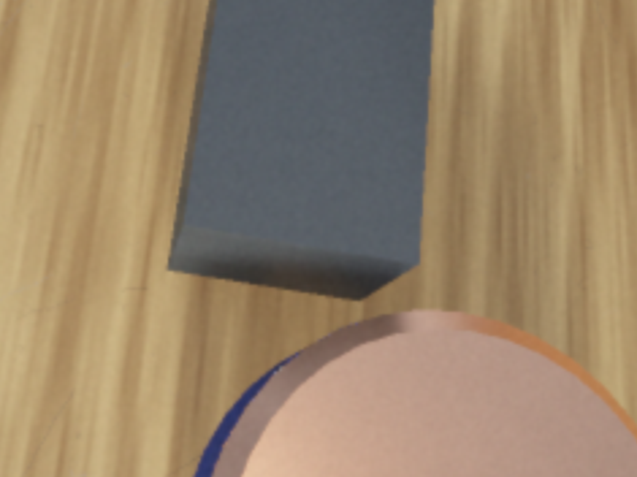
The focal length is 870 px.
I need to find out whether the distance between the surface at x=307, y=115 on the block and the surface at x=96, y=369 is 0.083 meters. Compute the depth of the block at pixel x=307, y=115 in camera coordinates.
0.157 meters

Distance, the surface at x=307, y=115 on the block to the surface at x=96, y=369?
0.066 meters

